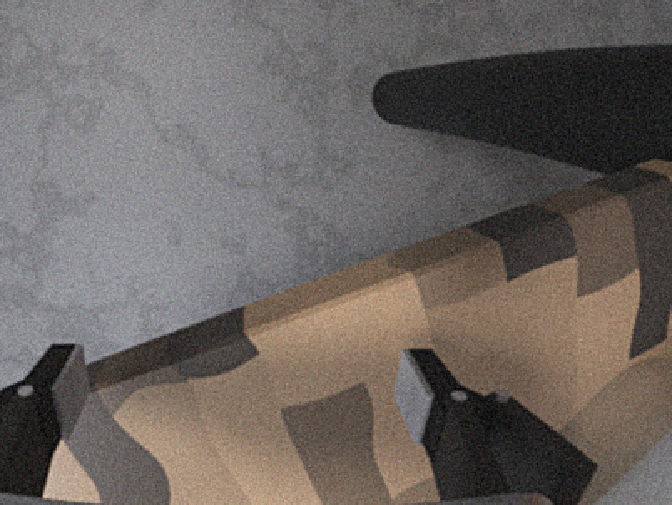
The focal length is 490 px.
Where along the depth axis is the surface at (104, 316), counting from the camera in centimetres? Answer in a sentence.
The camera is separated from the surface at (104, 316) by 81cm.
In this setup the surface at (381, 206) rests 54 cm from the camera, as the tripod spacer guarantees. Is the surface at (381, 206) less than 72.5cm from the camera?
yep
